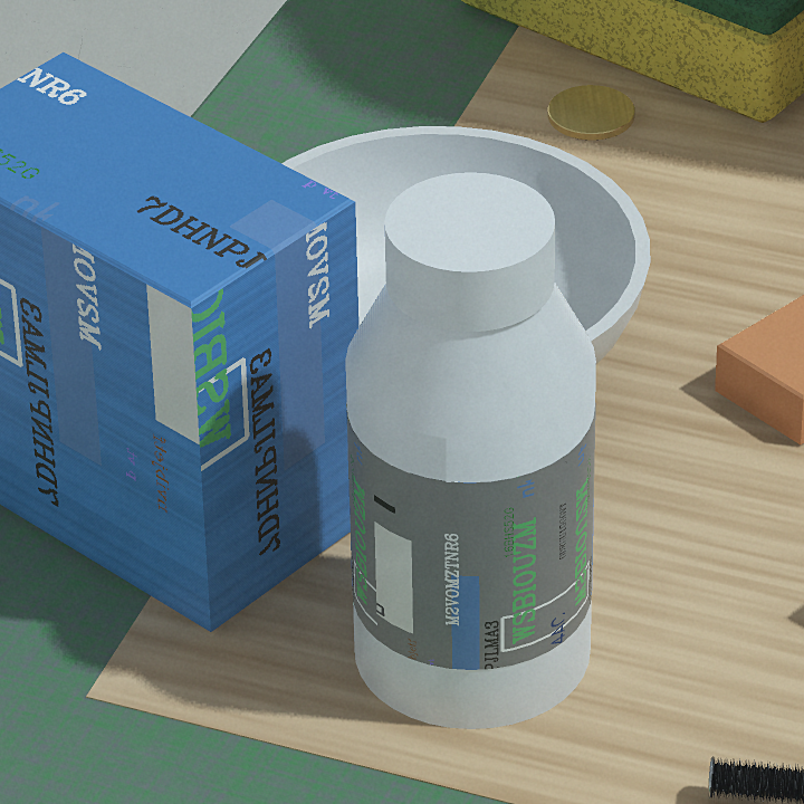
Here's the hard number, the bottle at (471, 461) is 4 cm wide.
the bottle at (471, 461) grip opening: 4 cm
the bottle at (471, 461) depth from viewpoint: 62 cm
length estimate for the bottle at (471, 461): 10 cm
